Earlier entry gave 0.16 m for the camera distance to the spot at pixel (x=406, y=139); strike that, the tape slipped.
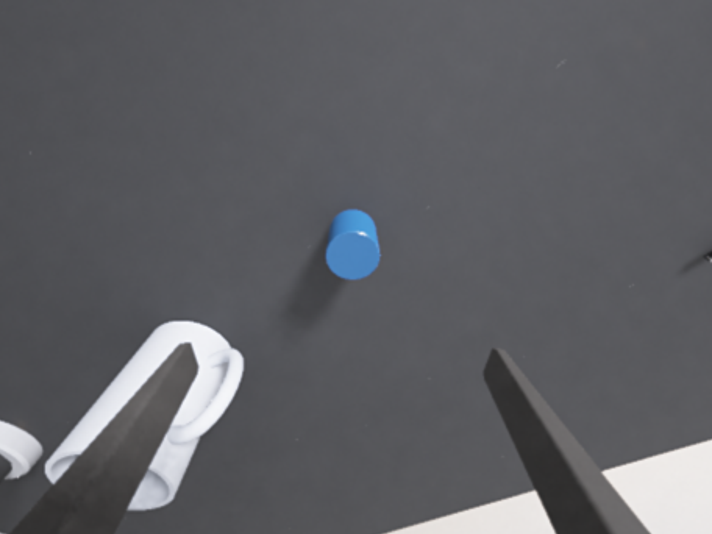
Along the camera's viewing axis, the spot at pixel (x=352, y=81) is 0.162 m out.
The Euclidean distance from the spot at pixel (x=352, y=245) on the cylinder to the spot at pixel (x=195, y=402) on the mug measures 0.152 m.
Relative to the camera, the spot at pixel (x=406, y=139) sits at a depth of 0.176 m.
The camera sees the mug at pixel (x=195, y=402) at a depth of 0.199 m.
